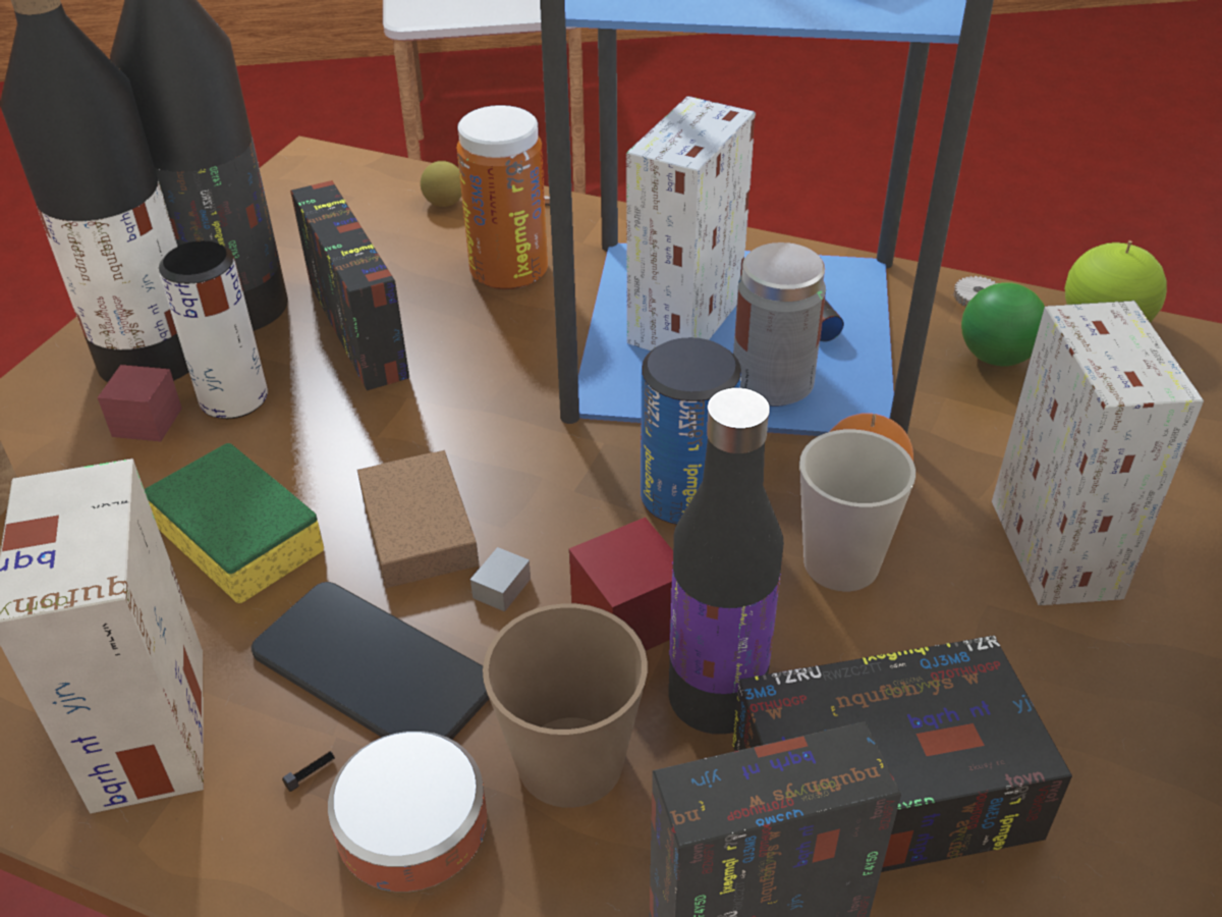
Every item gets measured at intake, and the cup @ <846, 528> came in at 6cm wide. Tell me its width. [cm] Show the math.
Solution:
True span ≈ 6.0 cm, as given
Answer: 6.0 cm
